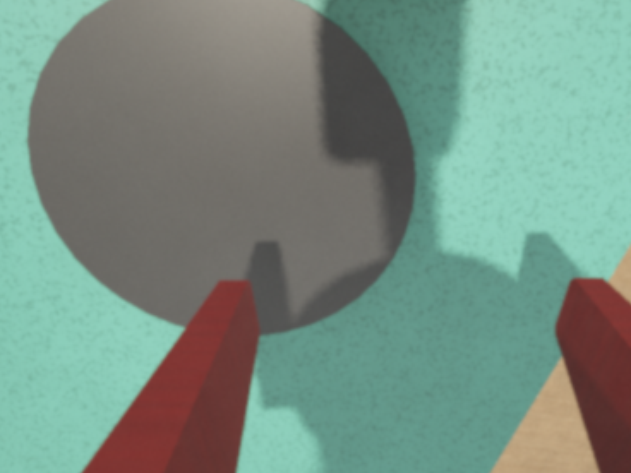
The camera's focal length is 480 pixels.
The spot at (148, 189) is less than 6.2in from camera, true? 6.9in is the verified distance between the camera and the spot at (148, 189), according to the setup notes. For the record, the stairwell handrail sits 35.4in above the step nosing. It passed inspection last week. No
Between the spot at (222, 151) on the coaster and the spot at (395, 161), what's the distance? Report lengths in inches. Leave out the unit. 2.4
